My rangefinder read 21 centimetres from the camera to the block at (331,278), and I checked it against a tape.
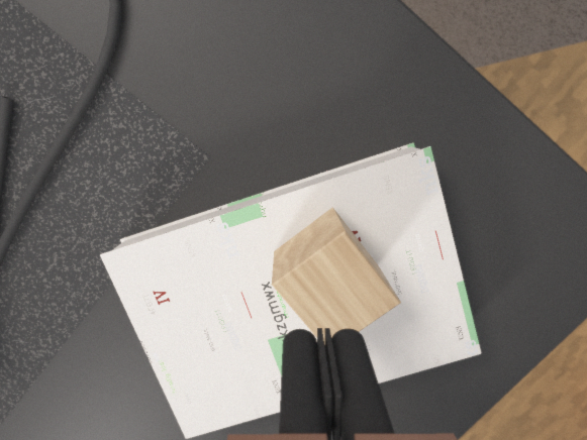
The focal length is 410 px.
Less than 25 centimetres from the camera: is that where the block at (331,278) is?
Yep

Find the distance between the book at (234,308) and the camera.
It's 27 centimetres away.

